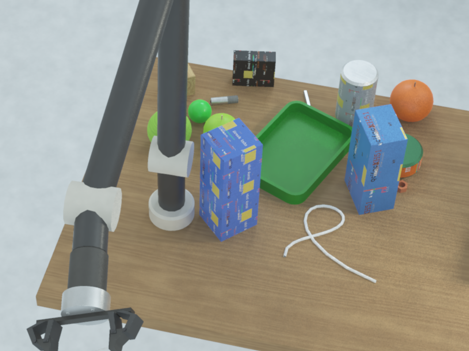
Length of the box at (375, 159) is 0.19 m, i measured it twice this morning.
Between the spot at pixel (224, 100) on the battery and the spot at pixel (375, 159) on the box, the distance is 0.37 m.
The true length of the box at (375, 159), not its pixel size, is 0.19 m.
